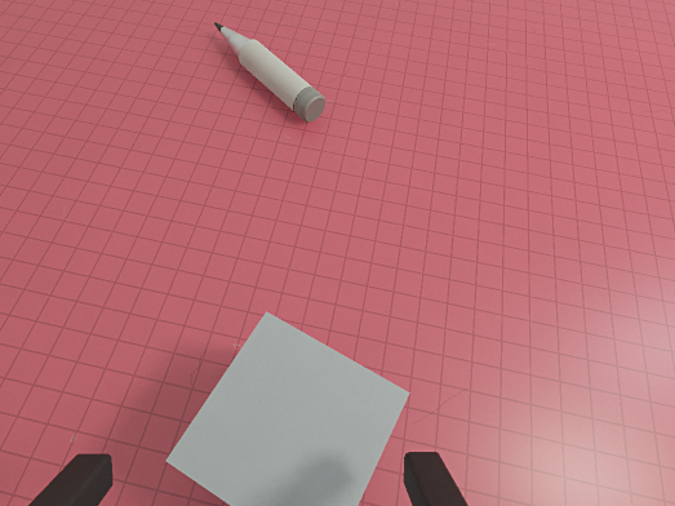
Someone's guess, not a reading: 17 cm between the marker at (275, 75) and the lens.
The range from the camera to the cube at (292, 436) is 11.5 cm.
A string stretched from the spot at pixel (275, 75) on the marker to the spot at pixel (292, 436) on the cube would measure 19.7 cm.
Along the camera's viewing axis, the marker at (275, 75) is 23.9 cm out.
